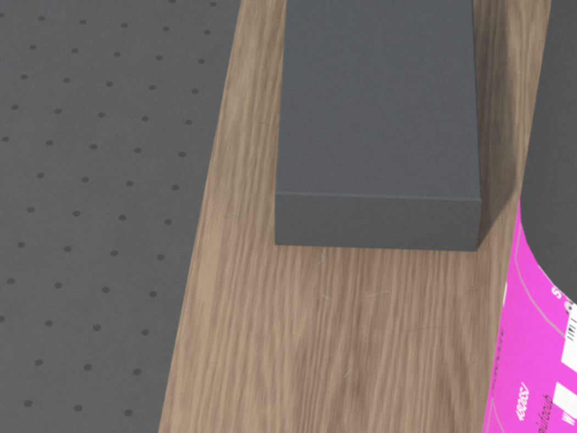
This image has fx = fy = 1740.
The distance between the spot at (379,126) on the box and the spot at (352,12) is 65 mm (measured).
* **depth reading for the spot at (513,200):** 691 mm
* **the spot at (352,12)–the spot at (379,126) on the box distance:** 65 mm
